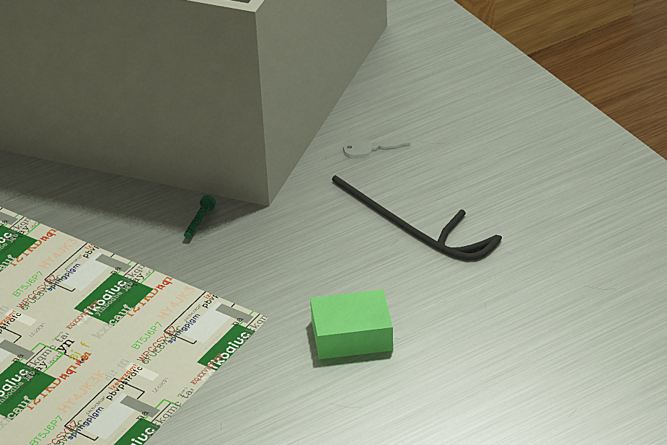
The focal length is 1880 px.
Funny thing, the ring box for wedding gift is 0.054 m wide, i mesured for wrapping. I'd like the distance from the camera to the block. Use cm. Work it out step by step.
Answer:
Actual size ~ 5.2 cm
Opposite edges: (313, 328), (390, 319)
Apparent size = sqrt((390 - 313)**2 + (328 - 319)**2) = 78 px
Depth = focal length * actual size / apparent size = 1880 * 5.2 / 78 = 125.3 cm
